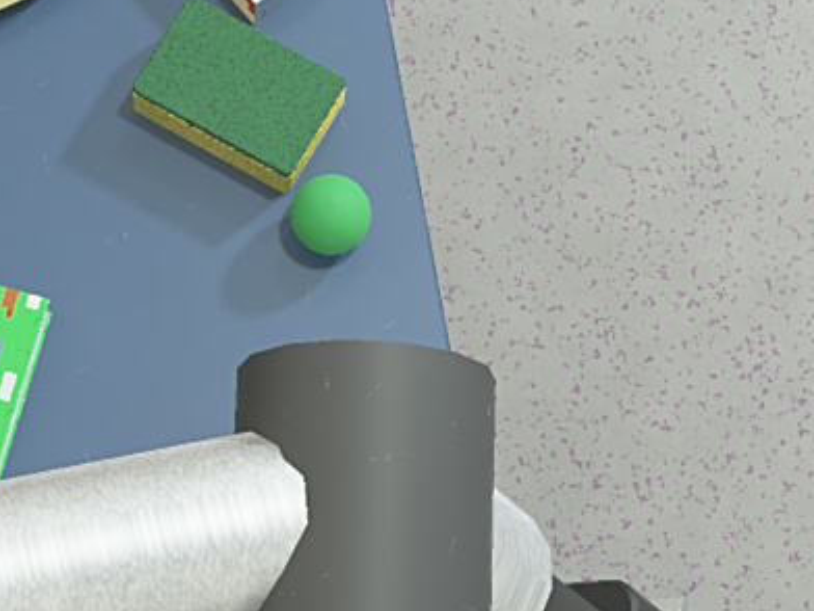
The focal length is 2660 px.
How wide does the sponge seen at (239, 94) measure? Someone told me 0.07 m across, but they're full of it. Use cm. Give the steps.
Depth ~ 144.1 cm
Endpoints: (207, 148), (269, 37)
Span in the image = sqrt((269 - 207)**2 + (148 - 37)**2) = 127 px
Real span = depth * span in the image / focal length = 144.1 * 127 / 2660 = 6.9 cm
